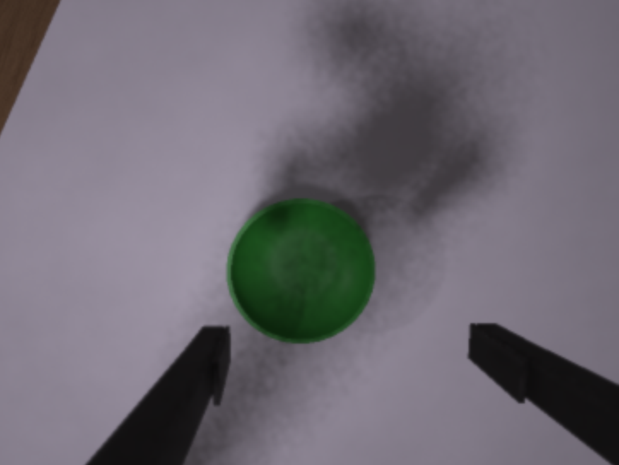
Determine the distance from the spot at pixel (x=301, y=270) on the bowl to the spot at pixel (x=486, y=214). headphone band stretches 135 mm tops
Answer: 140 mm
